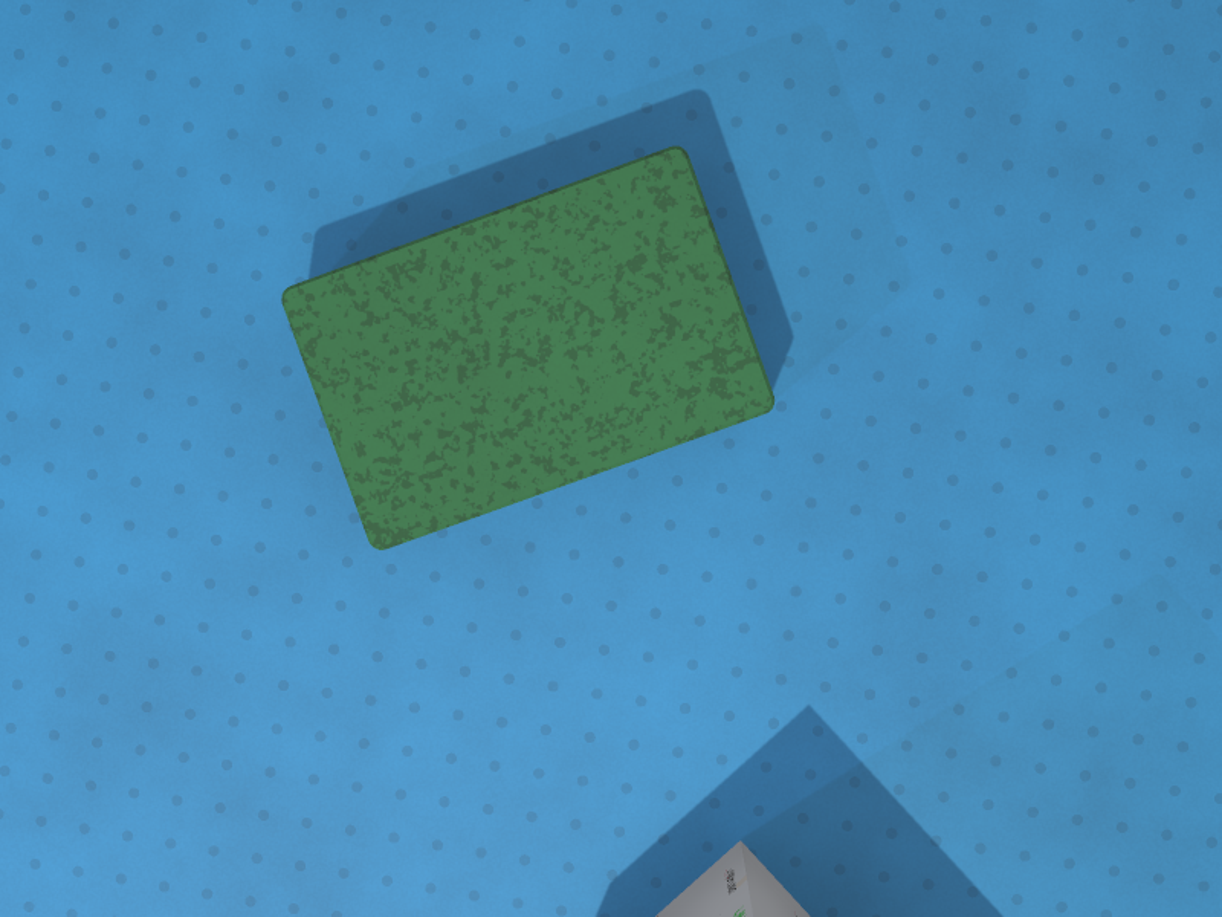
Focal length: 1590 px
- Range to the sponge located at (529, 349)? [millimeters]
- 406 millimetres
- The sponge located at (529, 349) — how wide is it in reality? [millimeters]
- 71 millimetres
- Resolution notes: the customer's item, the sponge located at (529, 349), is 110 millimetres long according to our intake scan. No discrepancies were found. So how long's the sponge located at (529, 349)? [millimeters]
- 110 millimetres
